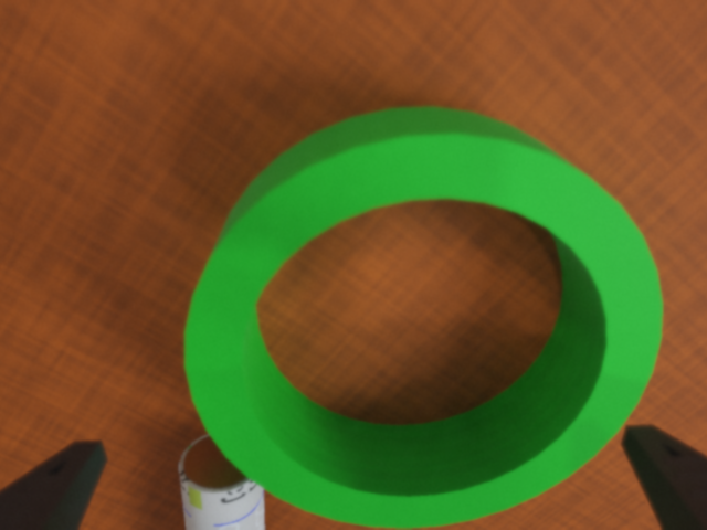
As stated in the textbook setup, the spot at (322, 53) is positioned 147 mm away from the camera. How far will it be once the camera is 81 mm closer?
Going by the figure you gave, it's 66 mm.
